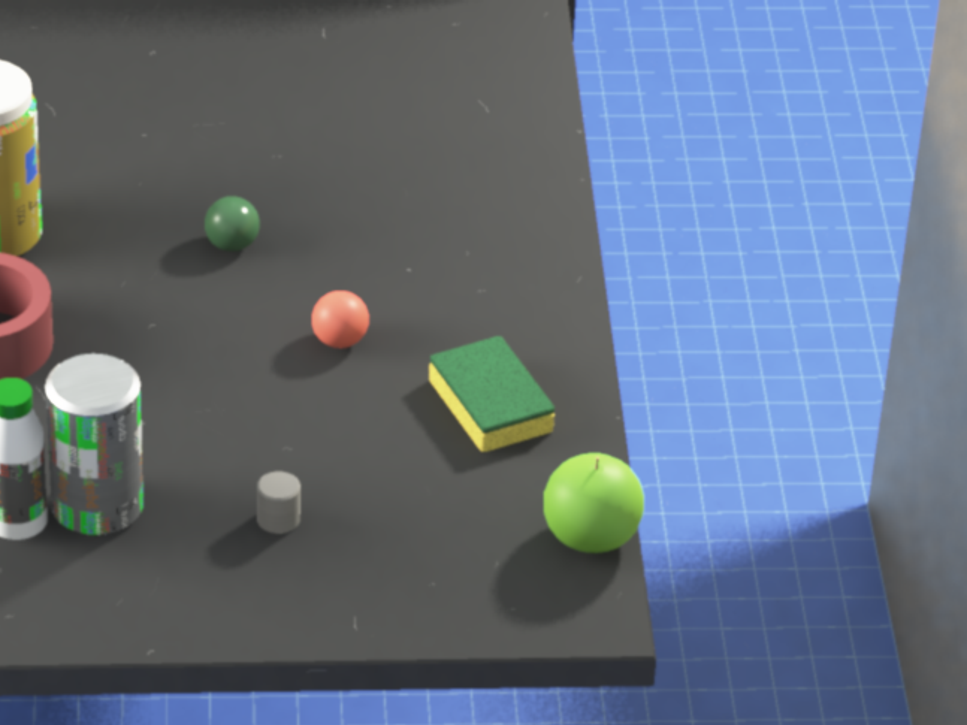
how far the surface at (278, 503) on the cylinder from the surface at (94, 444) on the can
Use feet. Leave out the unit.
0.5
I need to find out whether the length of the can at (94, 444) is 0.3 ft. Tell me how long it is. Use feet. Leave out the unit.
0.4
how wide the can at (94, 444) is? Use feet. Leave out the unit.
0.2
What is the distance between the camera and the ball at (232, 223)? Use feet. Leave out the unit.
9.8
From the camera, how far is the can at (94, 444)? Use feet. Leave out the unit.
8.9
